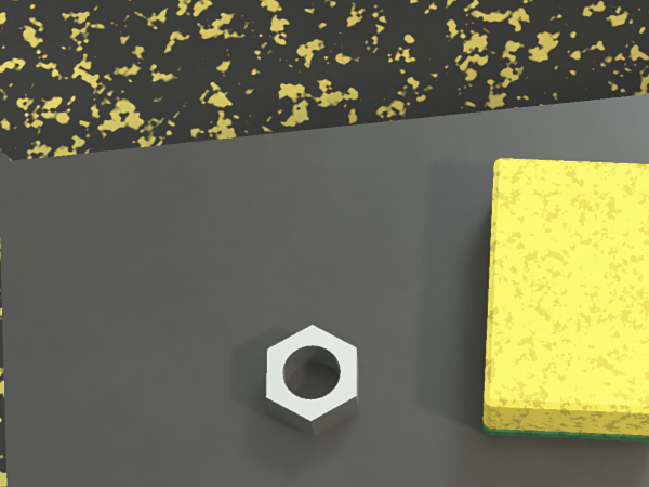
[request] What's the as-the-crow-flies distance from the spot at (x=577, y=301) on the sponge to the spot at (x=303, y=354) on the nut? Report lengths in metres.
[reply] 0.102 meters.
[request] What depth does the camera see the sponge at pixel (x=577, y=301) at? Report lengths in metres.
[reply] 0.653 meters.
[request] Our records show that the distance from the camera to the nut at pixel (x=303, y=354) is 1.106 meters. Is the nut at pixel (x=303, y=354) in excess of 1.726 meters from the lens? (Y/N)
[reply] N.
